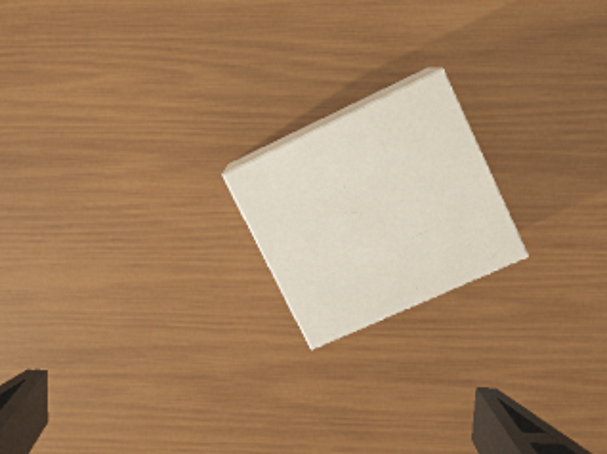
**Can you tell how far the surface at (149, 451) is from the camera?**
about 10 inches

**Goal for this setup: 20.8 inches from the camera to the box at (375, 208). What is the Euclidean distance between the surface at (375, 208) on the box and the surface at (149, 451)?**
about 5.9 inches

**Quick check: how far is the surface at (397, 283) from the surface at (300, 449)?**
about 3.7 inches

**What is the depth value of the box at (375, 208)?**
about 7.9 inches

